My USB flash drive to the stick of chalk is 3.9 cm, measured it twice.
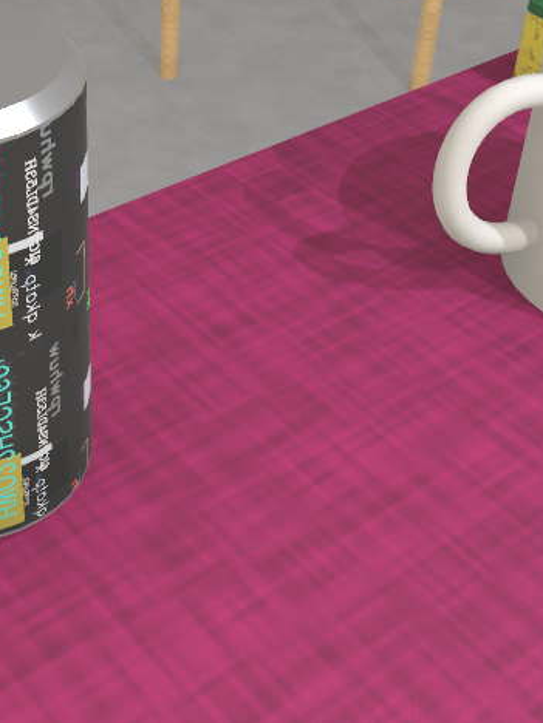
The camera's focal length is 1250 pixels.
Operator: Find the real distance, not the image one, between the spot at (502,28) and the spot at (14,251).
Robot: 194.3 cm
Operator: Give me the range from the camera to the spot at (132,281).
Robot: 40.1 cm
